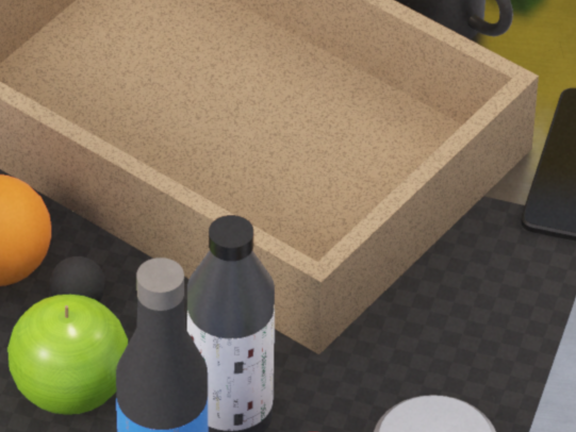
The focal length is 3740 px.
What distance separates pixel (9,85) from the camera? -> about 2.81 metres
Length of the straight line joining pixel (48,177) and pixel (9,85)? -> about 0.12 metres
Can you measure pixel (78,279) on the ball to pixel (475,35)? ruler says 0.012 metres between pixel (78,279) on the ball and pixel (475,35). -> Roughly 0.41 metres. The 0.012 metres figure must have the wrong number or unit.
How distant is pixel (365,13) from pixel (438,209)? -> about 0.18 metres
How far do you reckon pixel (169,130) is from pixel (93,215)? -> about 0.11 metres
